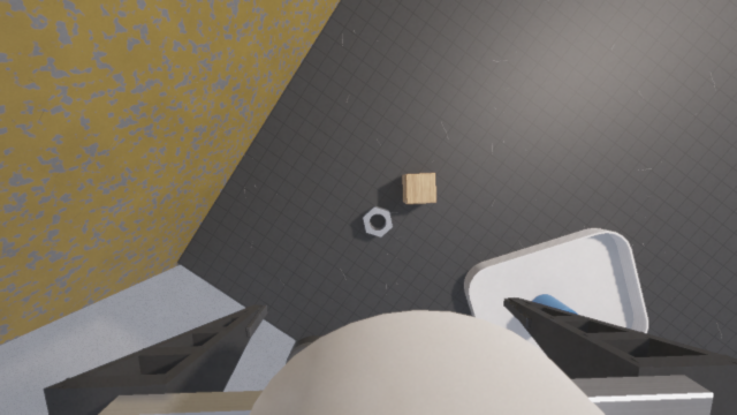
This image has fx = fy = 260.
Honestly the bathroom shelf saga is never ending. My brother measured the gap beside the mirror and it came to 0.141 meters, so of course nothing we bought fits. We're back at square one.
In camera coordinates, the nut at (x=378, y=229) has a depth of 0.376 meters.
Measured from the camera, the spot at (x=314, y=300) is 0.407 meters away.
